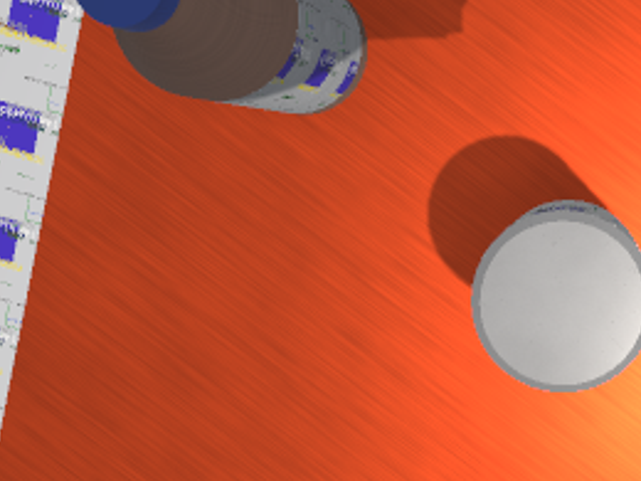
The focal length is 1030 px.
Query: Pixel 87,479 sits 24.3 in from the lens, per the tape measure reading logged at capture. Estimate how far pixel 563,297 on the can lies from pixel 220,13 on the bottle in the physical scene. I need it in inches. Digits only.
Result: 6.9
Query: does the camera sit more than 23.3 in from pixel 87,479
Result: yes
